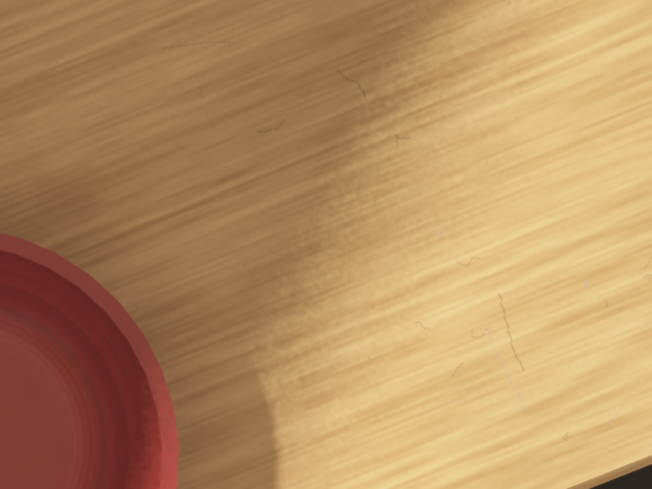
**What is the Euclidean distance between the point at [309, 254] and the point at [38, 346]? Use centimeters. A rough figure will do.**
5

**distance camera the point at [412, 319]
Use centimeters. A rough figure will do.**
43

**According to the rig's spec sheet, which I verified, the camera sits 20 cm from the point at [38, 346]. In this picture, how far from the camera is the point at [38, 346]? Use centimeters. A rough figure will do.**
20

